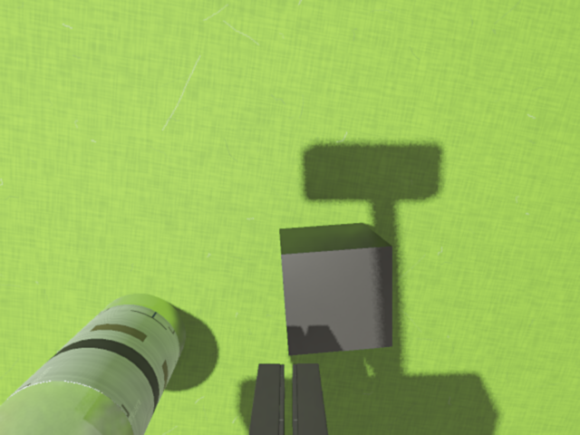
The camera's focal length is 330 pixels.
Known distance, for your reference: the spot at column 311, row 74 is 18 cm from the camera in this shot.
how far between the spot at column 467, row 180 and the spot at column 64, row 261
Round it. Approximately 24 cm
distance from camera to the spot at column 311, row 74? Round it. 18 cm
